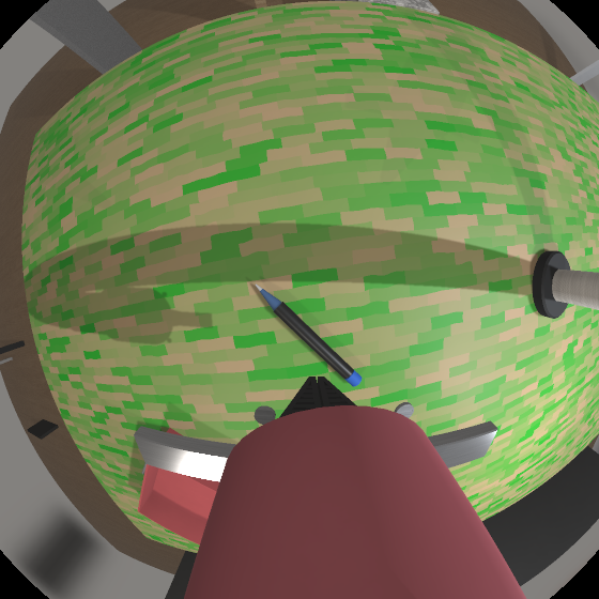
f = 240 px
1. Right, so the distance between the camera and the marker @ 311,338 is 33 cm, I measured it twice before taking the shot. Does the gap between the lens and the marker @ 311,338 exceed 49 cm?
No
